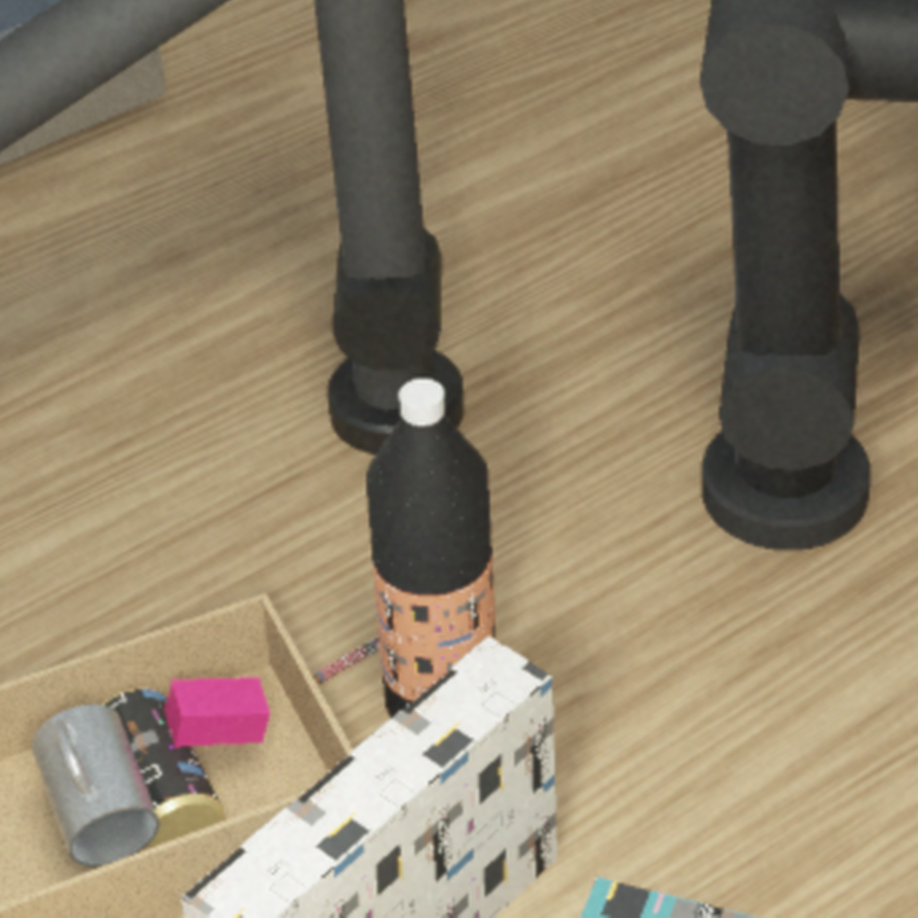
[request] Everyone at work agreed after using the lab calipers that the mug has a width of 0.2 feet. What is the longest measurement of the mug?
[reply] 0.3 feet
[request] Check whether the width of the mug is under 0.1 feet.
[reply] No
